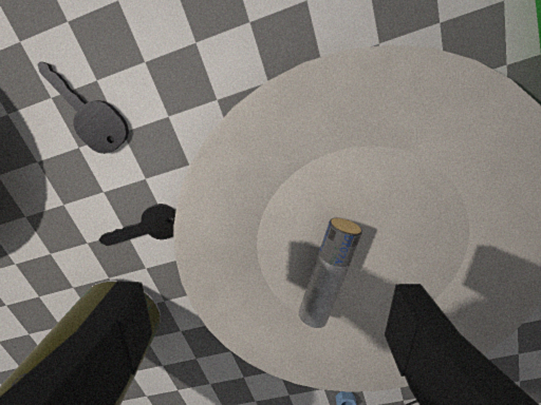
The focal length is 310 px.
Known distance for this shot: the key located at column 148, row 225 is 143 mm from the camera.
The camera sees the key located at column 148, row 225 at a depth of 143 mm.
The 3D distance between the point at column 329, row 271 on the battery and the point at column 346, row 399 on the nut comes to 96 mm.
